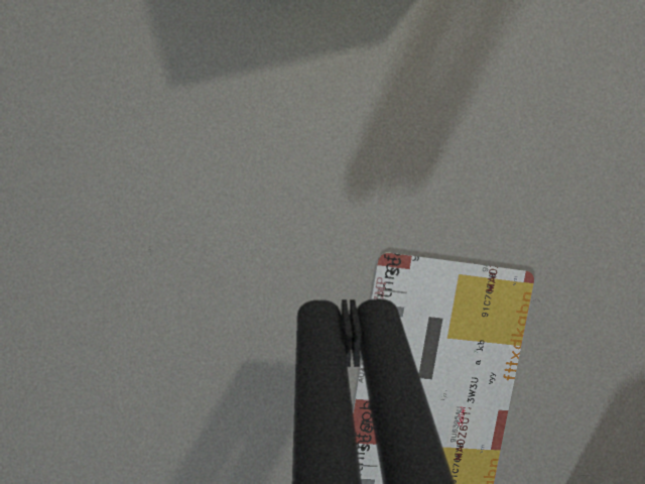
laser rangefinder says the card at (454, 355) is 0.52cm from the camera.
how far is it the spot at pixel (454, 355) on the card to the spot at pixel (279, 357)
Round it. Close to 6cm.
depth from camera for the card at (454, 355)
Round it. 0.52cm can't be right. It looks like about 14cm.
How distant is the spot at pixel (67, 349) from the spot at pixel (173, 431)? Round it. Somewhere around 4cm.
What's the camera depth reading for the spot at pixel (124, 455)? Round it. Around 13cm.
